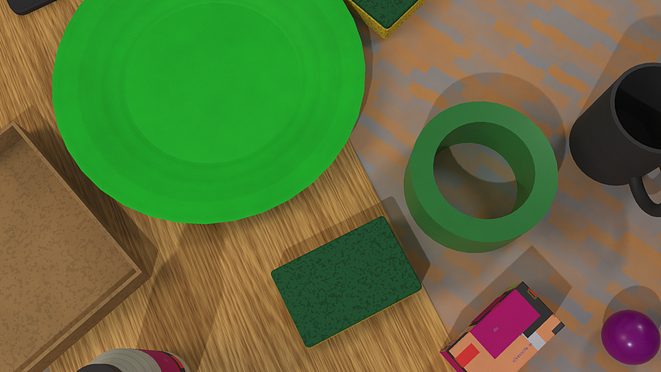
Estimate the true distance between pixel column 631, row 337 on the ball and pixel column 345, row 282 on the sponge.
8.1 inches
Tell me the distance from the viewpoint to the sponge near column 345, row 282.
18.7 inches
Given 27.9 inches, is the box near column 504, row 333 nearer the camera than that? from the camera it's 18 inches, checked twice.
yes
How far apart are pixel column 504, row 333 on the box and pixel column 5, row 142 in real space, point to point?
16.6 inches
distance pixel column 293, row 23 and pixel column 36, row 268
11.6 inches
